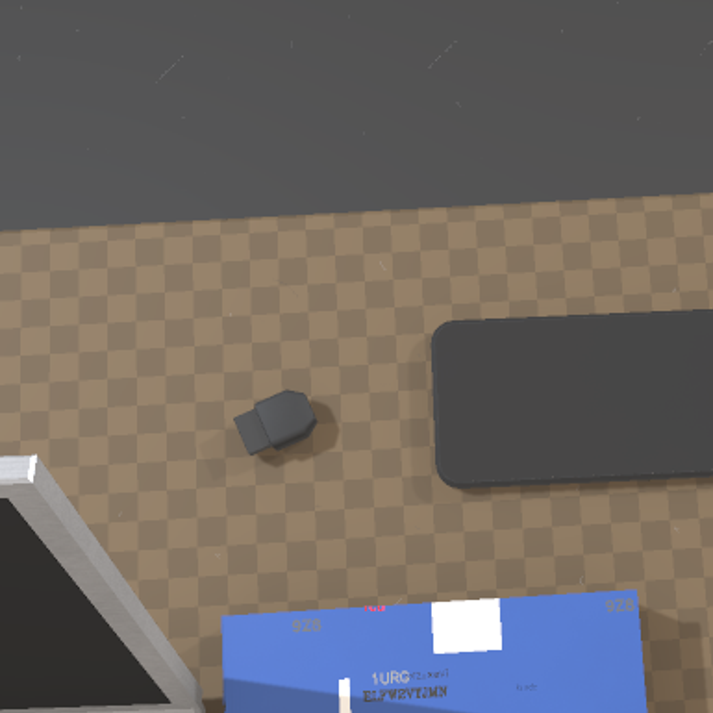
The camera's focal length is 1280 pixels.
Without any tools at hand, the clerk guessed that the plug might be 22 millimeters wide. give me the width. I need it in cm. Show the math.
Depth ~ 51.5 cm
Endpoints: (265, 398), (286, 446)
Size in pixels = sqrt((286 - 265)**2 + (446 - 398)**2) = 52 px
True size = depth * size in pixels / focal length = 51.5 * 52 / 1280 = 2.1 cm
